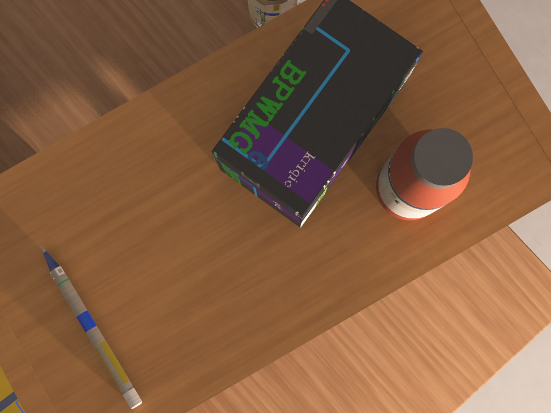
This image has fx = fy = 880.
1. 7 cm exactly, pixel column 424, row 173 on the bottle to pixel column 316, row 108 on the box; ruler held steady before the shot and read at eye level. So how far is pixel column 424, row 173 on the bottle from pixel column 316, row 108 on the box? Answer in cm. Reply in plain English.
It comes to 7 cm.
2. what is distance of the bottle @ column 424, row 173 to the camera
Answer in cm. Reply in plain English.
The depth is 37.3 cm.
